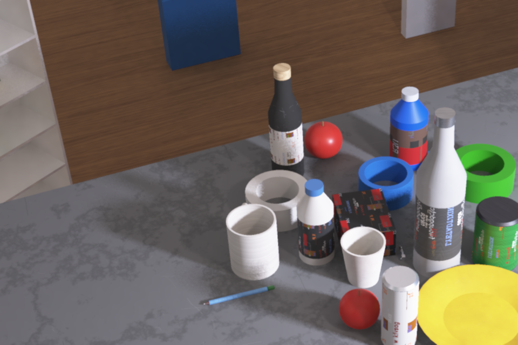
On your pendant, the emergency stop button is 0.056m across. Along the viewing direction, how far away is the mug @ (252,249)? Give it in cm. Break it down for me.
Real span ≈ 7.9 cm
Edge pixels: (228, 243), (277, 239)
Span in the image = √((277 − 228)² + (243 − 239)²) = 49 px
Focal length ≈ 980 px
Distance from the camera = focal length × real span ÷ span in the image = 980 × 7.9 ÷ 49 = 158.0 cm
